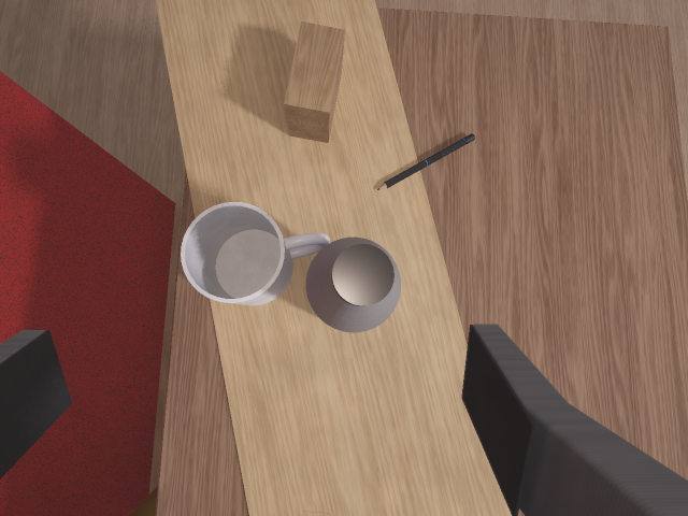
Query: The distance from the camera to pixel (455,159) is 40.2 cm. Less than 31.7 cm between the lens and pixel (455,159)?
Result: no
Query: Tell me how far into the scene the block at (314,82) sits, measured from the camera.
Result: 33.8 cm
